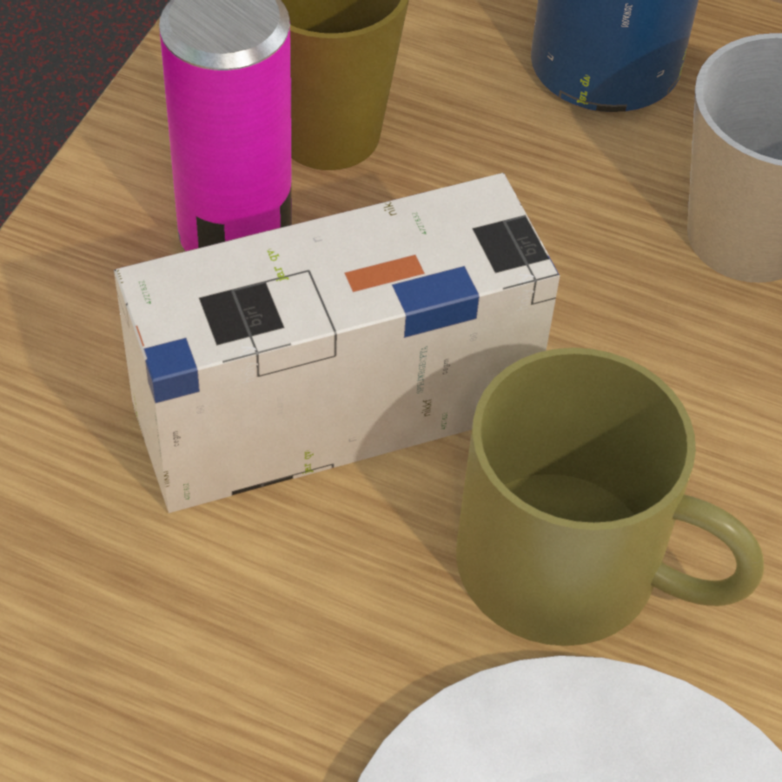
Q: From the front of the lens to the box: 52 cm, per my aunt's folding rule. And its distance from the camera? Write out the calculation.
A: Depth = 52.0 cm (your figure)
No estimate is needed, so the answer is 52.0 cm.
